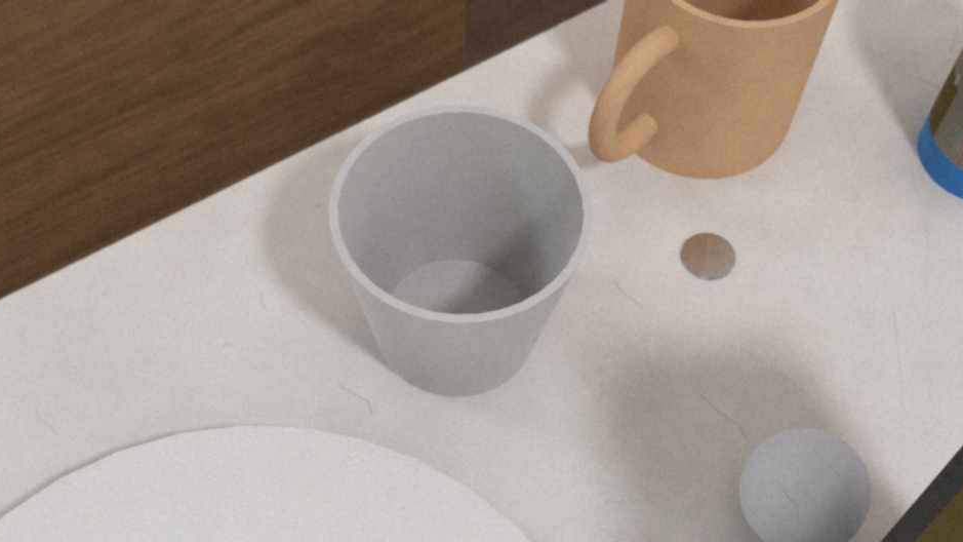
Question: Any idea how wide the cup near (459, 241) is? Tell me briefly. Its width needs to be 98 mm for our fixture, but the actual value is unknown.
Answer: Just about 84 mm.

